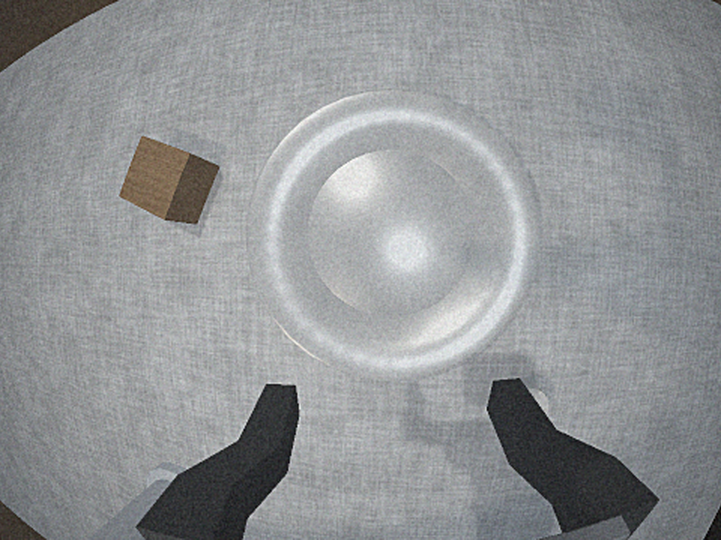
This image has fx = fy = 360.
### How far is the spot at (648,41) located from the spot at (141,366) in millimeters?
678 mm.

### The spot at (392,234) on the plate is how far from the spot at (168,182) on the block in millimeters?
199 mm.

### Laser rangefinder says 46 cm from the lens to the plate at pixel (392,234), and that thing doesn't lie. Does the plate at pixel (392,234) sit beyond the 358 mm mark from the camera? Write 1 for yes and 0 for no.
1

